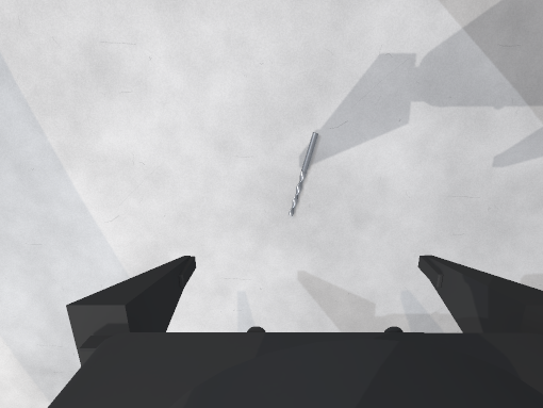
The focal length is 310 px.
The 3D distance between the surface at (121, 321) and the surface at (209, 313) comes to 14.8 centimeters.
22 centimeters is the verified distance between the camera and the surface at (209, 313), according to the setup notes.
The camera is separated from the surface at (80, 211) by 20.4 centimeters.
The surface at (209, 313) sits 22 centimeters from the camera.
